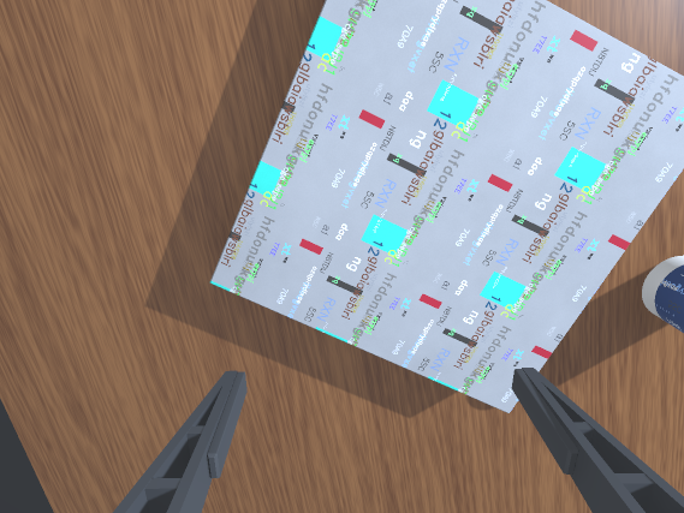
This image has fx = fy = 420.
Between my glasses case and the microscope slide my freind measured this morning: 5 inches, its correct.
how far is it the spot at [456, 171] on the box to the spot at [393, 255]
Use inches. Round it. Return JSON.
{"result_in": 3}
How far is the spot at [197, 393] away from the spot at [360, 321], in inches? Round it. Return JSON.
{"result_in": 7}
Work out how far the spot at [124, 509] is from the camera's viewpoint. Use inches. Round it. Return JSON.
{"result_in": 3}
